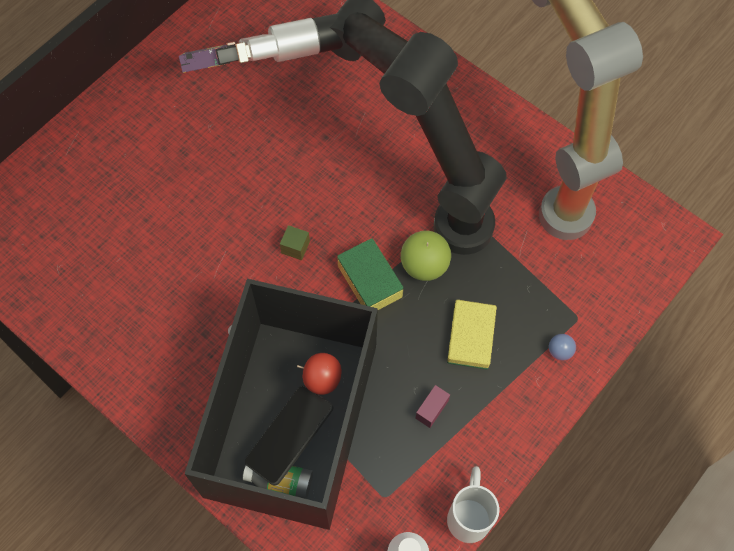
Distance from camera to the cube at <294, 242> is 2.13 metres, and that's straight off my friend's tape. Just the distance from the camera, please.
2.13 metres
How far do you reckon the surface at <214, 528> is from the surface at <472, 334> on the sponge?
1.44 metres
